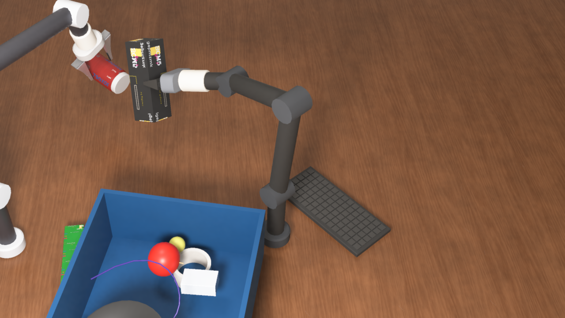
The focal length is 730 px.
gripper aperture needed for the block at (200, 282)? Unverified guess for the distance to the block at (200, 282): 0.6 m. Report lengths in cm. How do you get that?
Distance from the camera ~ 167.8 cm
Edge pixels: (198, 294), (200, 270)
Apparent size = sqrt((200 - 198)**2 + (294 - 270)**2) = 24 px
Physical size = distance from the camera * apparent size / focal length = 167.8 * 24 / 730 = 5.5 cm
